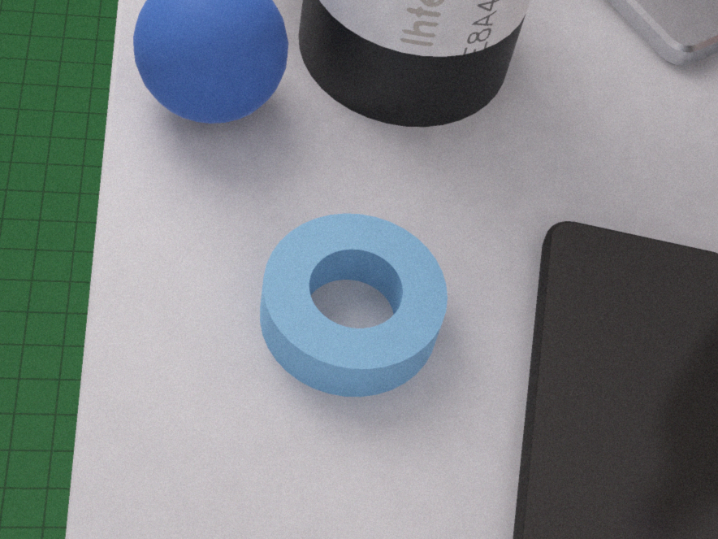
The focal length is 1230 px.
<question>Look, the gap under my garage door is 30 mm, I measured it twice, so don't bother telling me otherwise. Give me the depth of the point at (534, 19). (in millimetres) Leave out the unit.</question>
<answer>530</answer>
